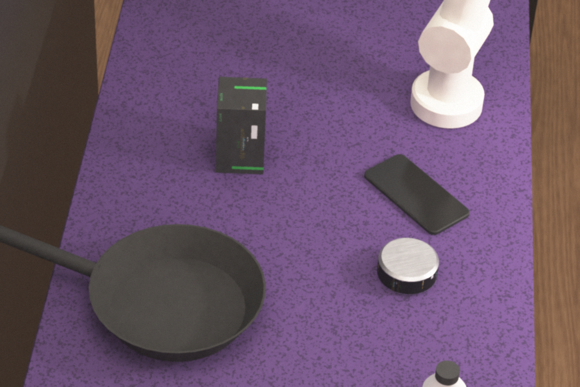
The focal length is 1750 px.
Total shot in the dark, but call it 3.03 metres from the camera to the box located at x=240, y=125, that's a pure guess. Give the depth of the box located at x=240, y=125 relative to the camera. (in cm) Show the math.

Real size ≈ 14.5 cm
Endpoints: (238, 173), (242, 77)
Apparent size = √((242 - 238)² + (173 - 77)²) = 96 px
Distance from the camera = focal length × real size / apparent size = 1750 × 14.5 / 96 = 264.3 cm
